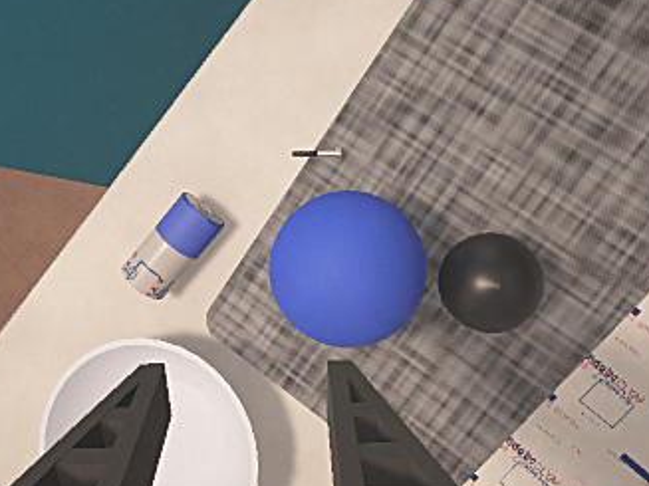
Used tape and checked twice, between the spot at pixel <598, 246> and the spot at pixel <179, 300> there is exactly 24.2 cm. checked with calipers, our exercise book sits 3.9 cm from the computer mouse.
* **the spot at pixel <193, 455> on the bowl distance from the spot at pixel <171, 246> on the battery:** 13.2 cm
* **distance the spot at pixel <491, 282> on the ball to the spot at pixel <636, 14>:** 16.5 cm
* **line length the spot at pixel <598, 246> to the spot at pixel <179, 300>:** 24.2 cm
